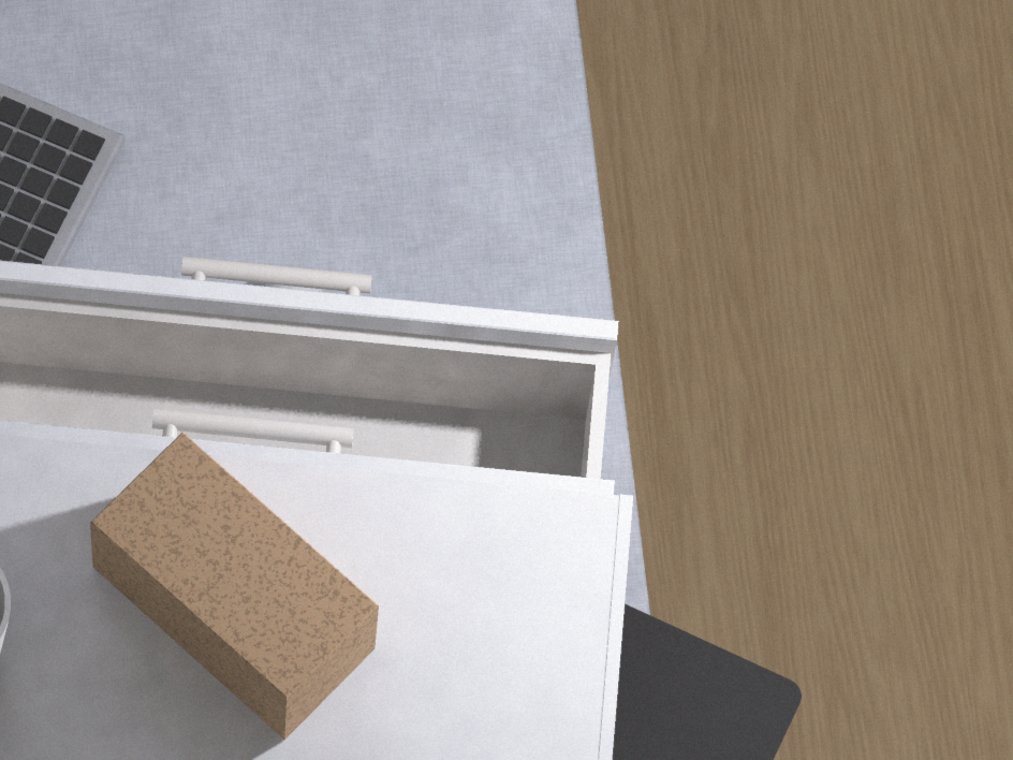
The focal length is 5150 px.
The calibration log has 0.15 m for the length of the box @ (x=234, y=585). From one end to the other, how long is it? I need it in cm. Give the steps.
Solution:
Physical size = 15.0 cm (from the question)
So the length is 15.0 cm.
